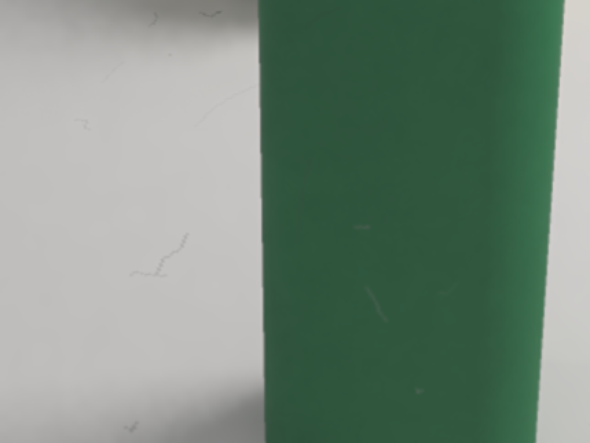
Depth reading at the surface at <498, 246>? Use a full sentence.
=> The z-distance from the camera to the surface at <498, 246> is 0.252 m.
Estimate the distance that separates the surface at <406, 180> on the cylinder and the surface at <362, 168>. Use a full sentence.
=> In the real scene, the surface at <406, 180> on the cylinder and the surface at <362, 168> are separated by 0.005 m, point to point.
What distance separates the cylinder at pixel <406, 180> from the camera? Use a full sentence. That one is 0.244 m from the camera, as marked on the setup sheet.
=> The distance between the lens and the cylinder at pixel <406, 180> is 0.244 m.
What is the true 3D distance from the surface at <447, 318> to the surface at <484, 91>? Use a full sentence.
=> From the surface at <447, 318> to the surface at <484, 91> it is 0.03 m.
